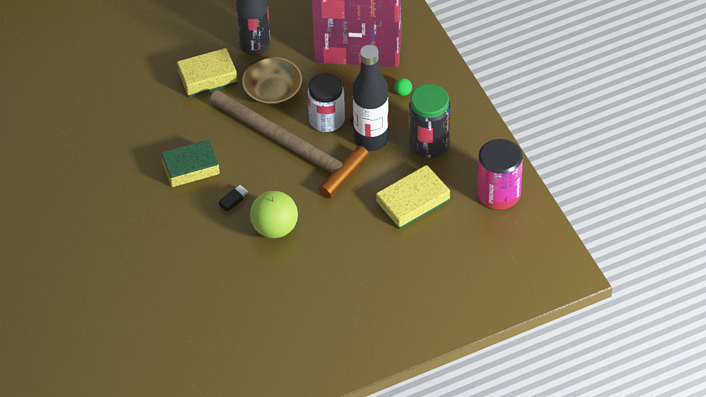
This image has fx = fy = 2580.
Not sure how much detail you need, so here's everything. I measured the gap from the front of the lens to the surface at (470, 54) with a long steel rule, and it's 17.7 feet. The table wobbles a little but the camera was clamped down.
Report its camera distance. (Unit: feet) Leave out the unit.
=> 17.7
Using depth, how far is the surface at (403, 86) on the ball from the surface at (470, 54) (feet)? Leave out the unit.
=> 3.5
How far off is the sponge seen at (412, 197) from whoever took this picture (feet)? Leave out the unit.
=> 13.8
